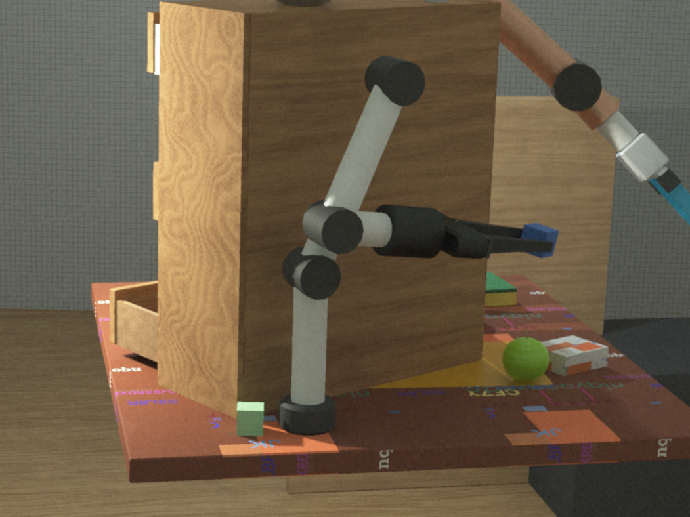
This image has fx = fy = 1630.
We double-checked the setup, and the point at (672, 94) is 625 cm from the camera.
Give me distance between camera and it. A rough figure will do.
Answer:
625 cm
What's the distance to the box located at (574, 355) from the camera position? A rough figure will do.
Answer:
244 cm
